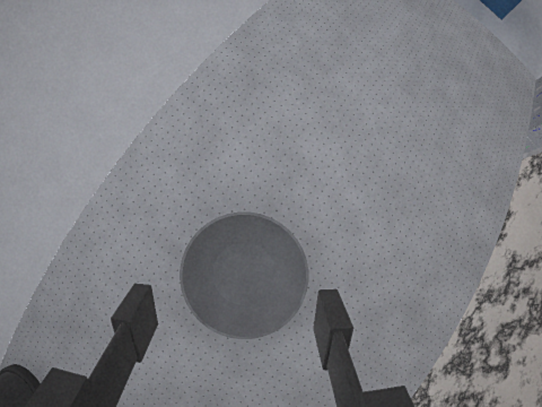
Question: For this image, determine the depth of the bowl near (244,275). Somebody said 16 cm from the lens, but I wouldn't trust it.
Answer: ~33.4 cm.

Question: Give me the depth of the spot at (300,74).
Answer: ~38.3 cm.

